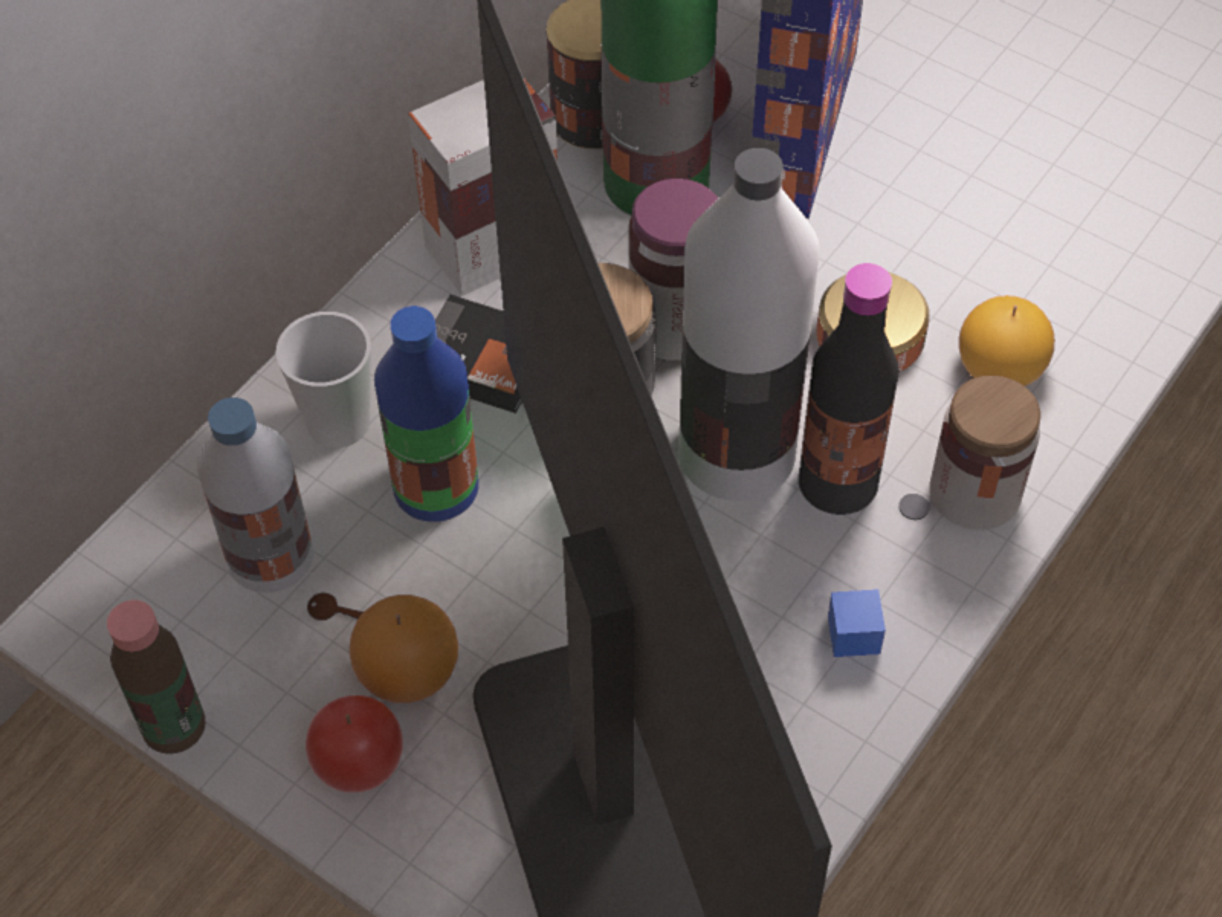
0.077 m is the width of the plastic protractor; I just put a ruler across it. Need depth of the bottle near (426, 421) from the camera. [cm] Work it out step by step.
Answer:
Physical size ≈ 6.1 cm
Opposite edges: (381, 419), (469, 408)
Size in the image = √((469 - 381)² + (419 - 408)²) = 89 px
Focal length ≈ 2000 px
Distance from the camera = focal length × physical size / size in the image = 2000 × 6.1 / 89 = 137.1 cm
